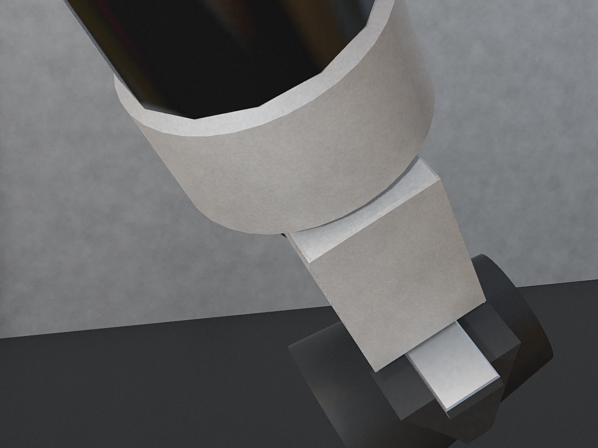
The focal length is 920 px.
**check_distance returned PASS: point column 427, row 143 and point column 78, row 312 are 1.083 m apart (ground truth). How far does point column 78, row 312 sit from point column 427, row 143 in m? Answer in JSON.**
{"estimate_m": 1.083}

